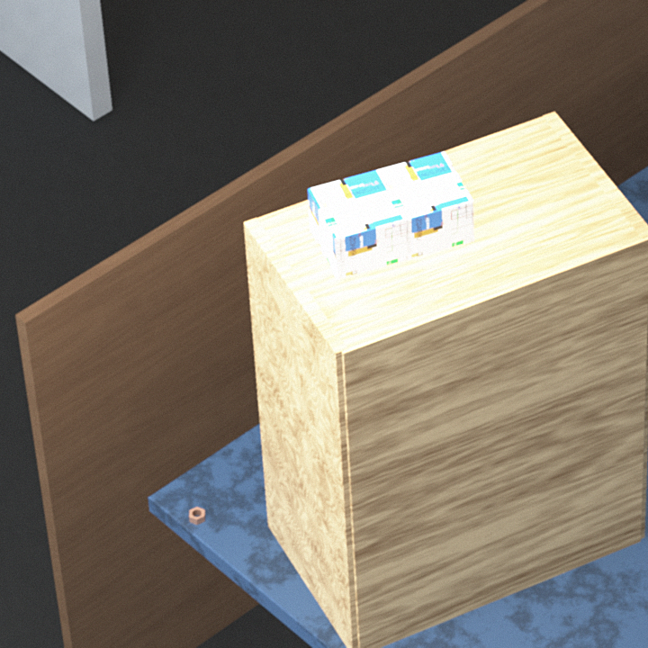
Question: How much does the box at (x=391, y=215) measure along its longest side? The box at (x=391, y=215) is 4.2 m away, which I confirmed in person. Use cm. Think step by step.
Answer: Depth = 420.0 cm, as given
Opposite edges: (314, 236), (468, 193)
Size in the image = √((468 − 314)² + (236 − 193)²) = 160 px
Focal length ≈ 3490 px
Physical size = depth × size in the image / focal length = 420.0 × 160 / 3490 = 19.3 cm
